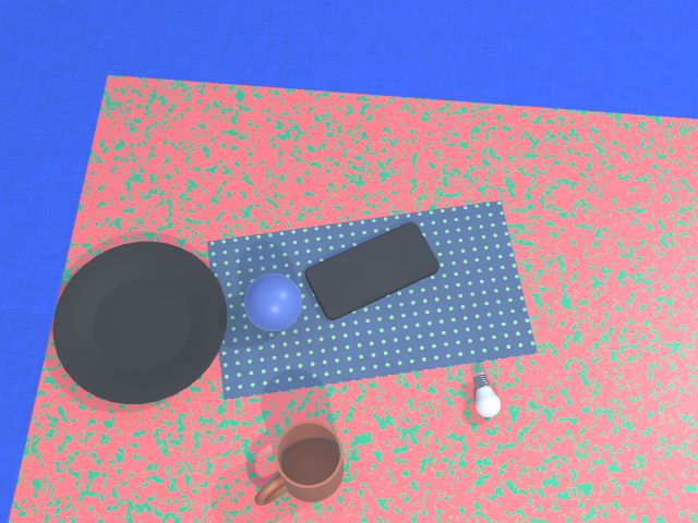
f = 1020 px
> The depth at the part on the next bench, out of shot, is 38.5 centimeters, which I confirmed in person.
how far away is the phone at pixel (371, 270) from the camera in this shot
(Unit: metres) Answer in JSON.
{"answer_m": 1.219}
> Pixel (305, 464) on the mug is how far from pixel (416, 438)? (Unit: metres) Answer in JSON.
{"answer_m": 0.127}
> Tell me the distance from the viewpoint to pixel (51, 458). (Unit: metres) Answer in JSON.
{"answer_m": 1.14}
